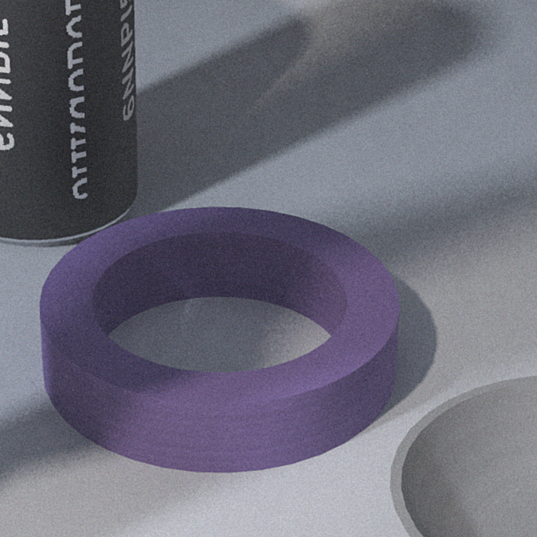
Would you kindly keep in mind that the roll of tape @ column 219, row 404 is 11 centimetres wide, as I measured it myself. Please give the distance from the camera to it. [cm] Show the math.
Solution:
Actual span = 11.0 cm (from the question)
Endpoints: (40, 334), (396, 344)
Span in the image = √((396 - 40)² + (344 - 334)²) = 356 px
Focal length ≈ 2310 px
Depth = focal length × actual span / span in the image = 2310 × 11.0 / 356 = 71.4 cm
